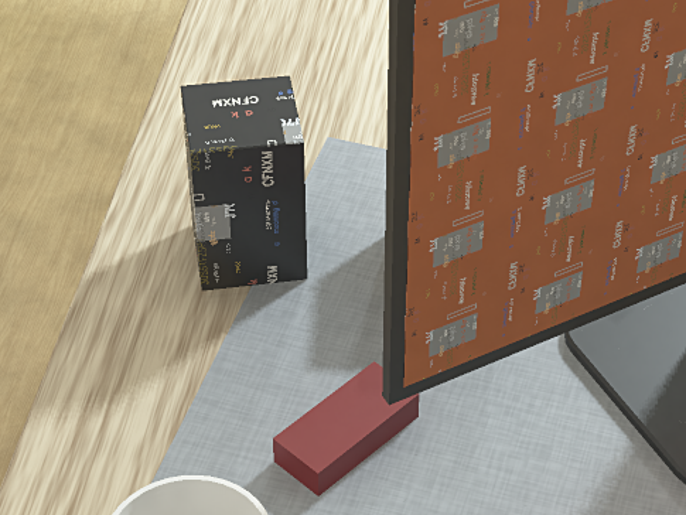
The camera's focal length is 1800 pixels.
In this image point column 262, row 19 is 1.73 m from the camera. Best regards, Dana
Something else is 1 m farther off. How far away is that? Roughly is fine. 2.73 m
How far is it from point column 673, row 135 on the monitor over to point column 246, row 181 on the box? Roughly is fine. 0.36 m
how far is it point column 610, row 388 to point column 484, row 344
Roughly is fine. 0.2 m
